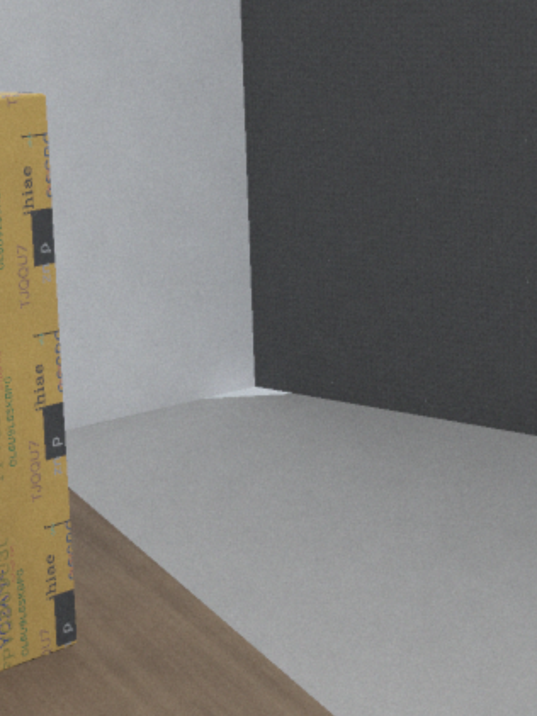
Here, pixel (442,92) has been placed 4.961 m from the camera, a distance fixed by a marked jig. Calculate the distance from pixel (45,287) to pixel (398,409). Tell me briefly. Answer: Straight-line distance, pixel (45,287) to pixel (398,409): 4.559 m.
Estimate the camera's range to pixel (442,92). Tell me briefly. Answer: Seen from the camera, pixel (442,92) lies at a depth of 4.961 m.
